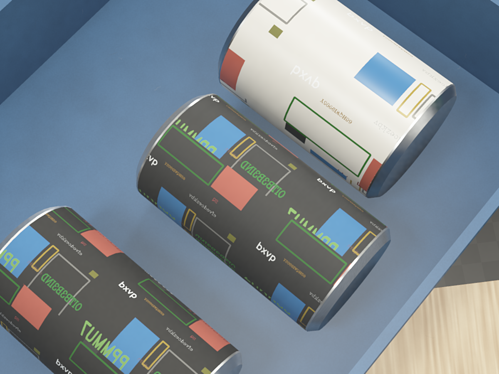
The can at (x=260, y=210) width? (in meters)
Close to 0.064 meters.
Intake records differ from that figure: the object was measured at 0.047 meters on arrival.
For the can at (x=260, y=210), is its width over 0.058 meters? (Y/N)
N
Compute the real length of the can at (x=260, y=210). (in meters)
It's 0.094 meters long.
